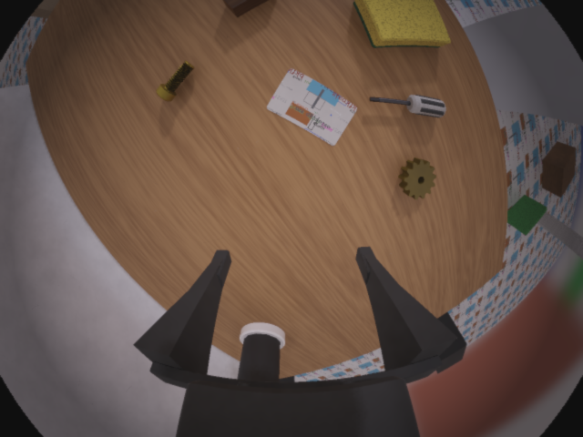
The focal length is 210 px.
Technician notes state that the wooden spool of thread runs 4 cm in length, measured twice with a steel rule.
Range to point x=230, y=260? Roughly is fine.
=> 14 cm
